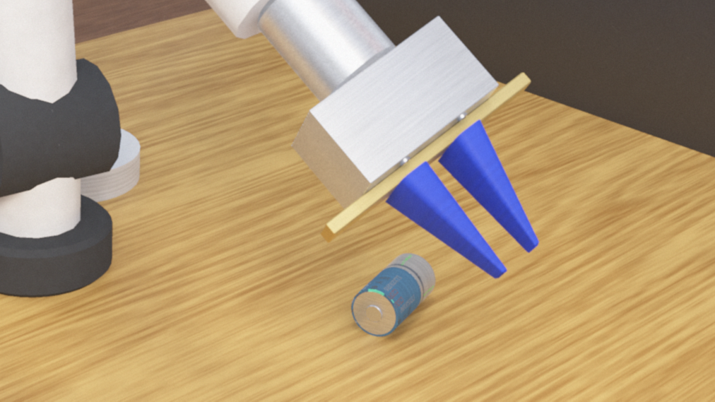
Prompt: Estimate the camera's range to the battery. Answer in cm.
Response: 99.7 cm

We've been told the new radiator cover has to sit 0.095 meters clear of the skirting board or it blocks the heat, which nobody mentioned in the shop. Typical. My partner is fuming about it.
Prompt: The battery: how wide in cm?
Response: 3.3 cm

